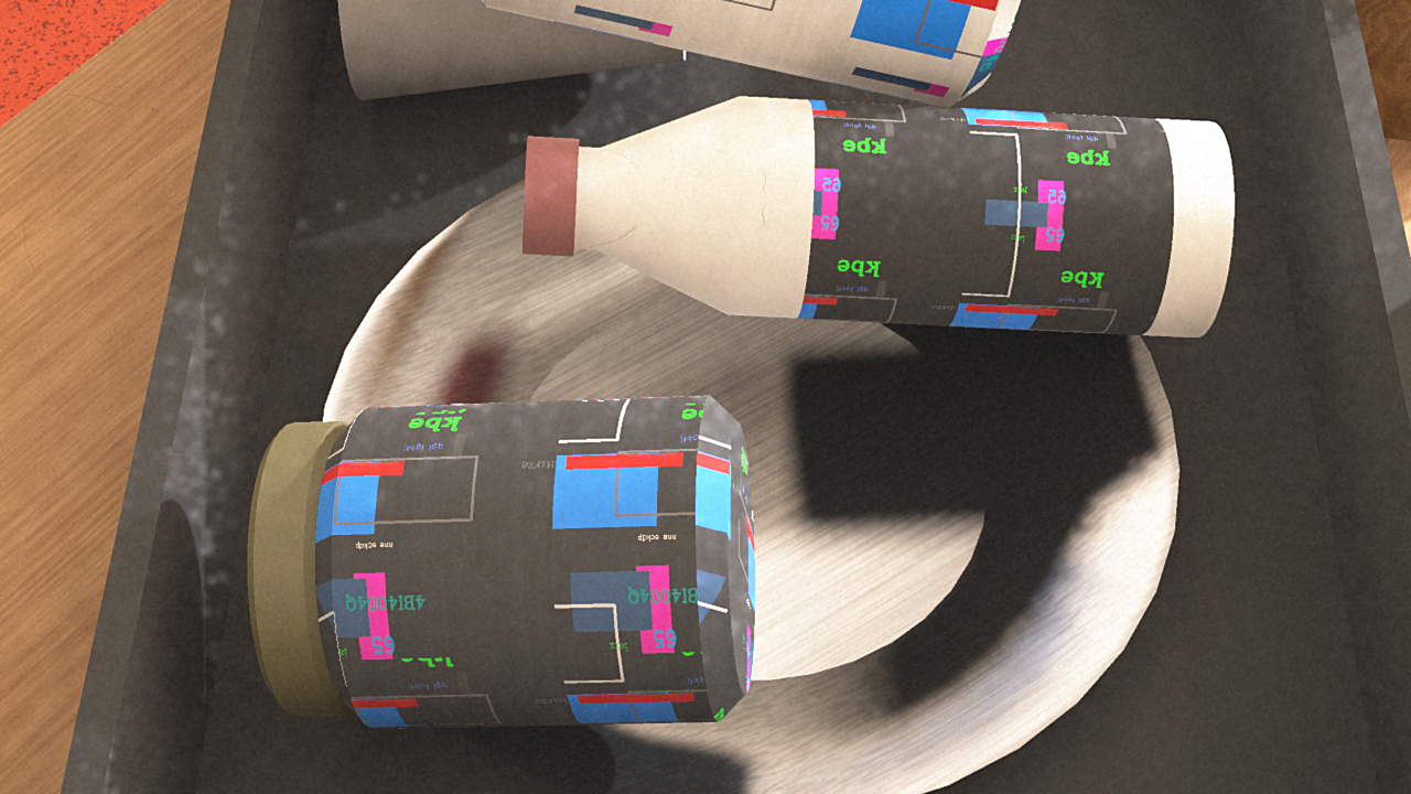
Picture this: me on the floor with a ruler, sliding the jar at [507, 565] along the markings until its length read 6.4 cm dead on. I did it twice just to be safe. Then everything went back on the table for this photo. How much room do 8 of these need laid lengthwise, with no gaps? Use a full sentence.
Going by the figure you gave, it's 51.2 cm.
